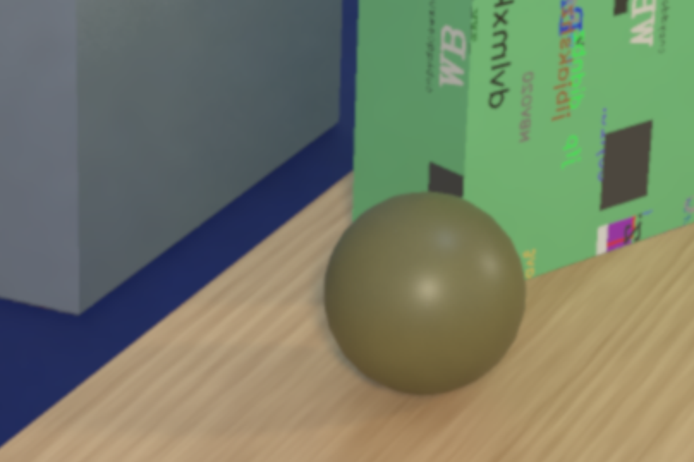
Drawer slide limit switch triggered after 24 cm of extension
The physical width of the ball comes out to 6 cm.
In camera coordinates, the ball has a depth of 80 cm.
